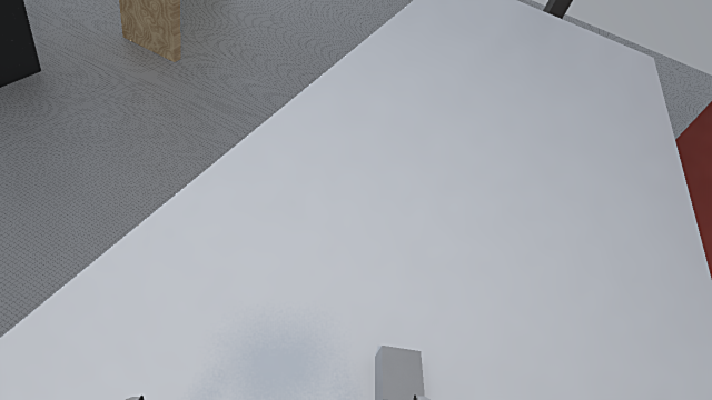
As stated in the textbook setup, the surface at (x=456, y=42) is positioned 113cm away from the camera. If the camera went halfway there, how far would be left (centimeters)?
56.5 cm

